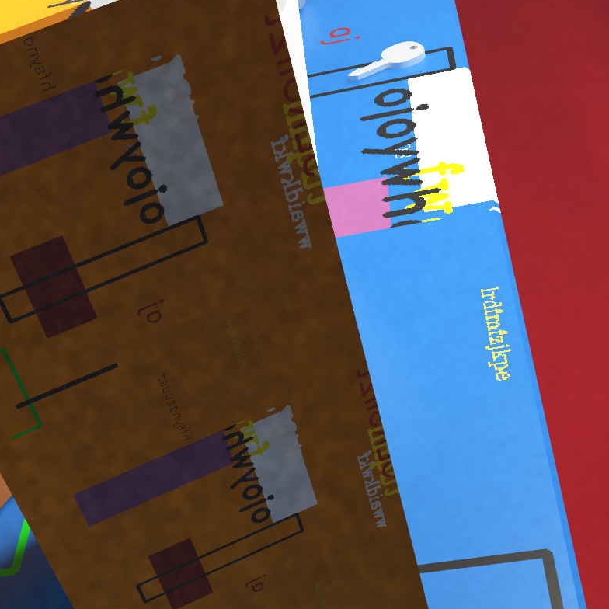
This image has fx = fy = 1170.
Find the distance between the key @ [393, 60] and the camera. approx. 56 centimetres
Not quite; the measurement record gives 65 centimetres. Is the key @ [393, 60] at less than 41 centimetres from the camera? no
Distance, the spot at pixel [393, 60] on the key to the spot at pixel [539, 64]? approx. 187 centimetres
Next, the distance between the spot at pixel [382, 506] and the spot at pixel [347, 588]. approx. 2 centimetres
